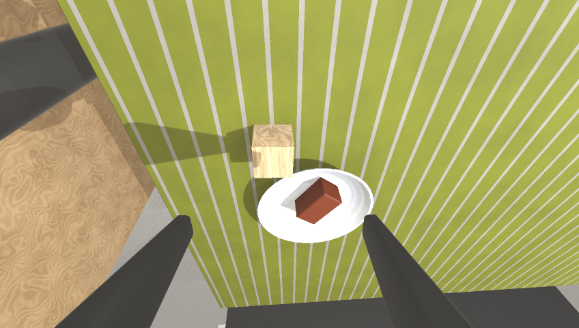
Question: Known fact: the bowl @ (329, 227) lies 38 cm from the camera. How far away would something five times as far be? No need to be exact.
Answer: 190 cm

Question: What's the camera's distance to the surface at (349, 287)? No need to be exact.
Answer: around 58 cm

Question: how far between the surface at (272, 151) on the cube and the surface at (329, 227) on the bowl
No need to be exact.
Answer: around 20 cm

